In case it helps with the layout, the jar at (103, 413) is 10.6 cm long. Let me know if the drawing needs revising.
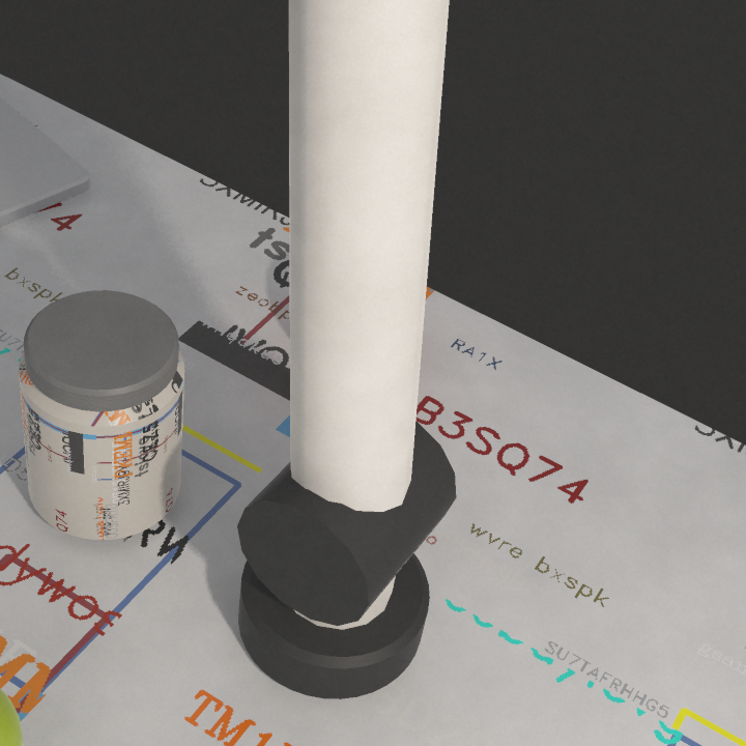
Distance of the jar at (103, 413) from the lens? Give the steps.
True span = 10.6 cm, as given
Edge pixels: (101, 290), (101, 539)
Apparent span = 539 − 290 = 249 px
Focal length ≈ 1380 px
Depth = focal length × true span ÷ apparent span = 1380 × 10.6 ÷ 249 = 58.7 cm
